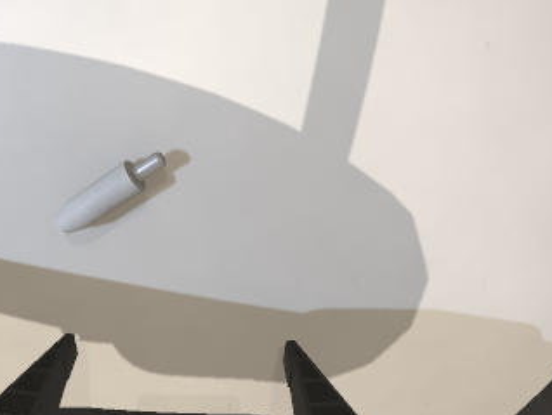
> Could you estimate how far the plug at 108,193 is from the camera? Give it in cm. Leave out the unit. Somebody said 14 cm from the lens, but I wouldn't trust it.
13.2
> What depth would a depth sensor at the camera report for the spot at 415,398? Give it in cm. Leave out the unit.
19.4
